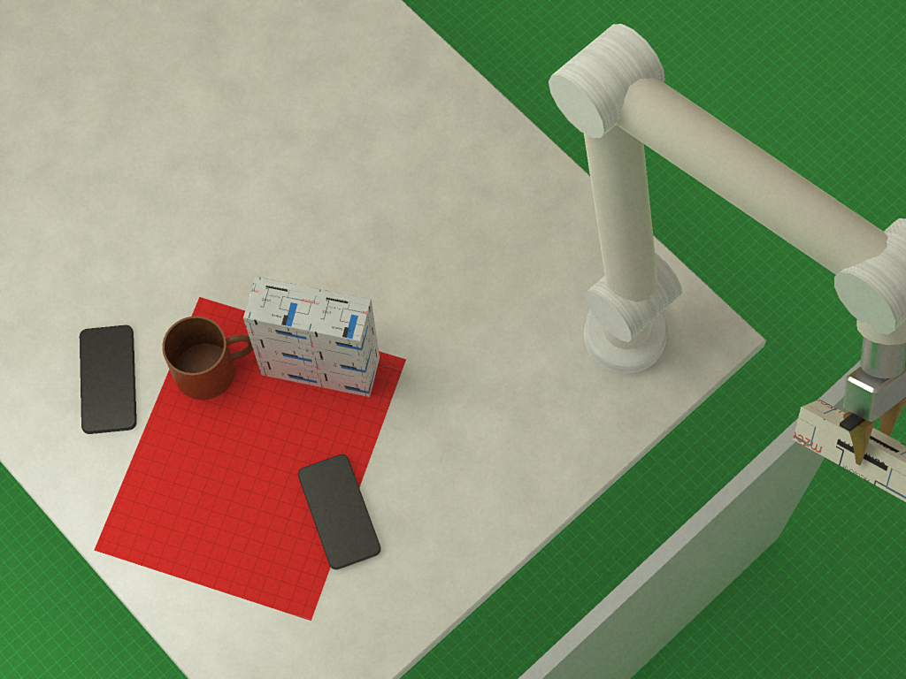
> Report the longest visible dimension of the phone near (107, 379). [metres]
~0.16 m
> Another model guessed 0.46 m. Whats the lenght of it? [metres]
~0.16 m
